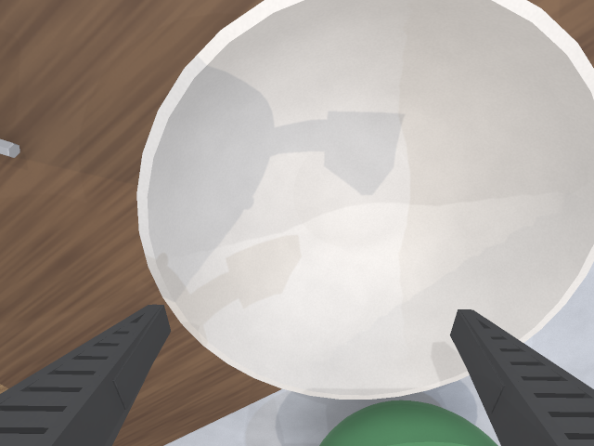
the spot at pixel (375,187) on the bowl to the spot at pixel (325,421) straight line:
199 mm
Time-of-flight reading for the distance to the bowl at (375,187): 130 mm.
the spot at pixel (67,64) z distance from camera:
120 mm
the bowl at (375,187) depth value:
130 mm
